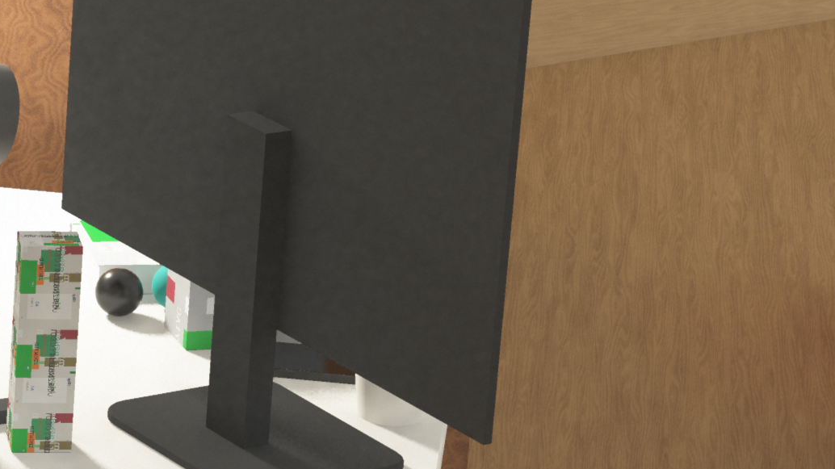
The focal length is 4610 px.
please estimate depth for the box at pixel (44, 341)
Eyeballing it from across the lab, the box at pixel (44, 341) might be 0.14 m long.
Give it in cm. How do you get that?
Real size ≈ 18.3 cm
Edge pixels: (38, 452), (50, 231)
Size in the image = √((50 - 38)² + (452 - 231)²) = 221 px
Depth = focal length × real size / size in the image = 4610 × 18.3 / 221 = 381.7 cm
